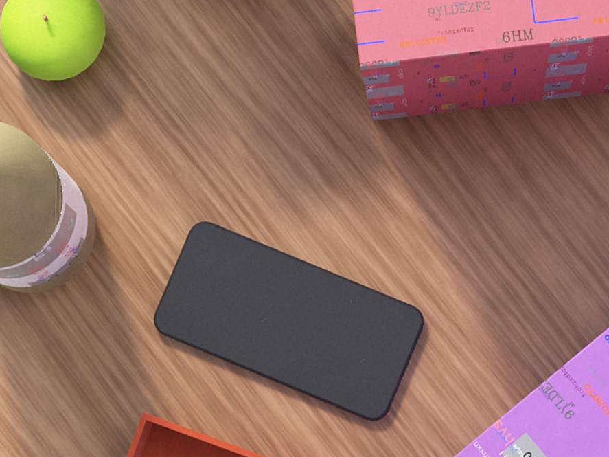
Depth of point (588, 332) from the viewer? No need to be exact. around 1.8 meters
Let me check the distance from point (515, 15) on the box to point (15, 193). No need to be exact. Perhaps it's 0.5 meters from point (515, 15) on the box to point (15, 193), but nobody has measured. around 0.3 meters
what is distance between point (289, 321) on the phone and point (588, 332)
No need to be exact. around 0.2 meters
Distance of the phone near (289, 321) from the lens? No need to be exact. around 1.8 meters
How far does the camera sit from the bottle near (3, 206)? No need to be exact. around 1.6 meters
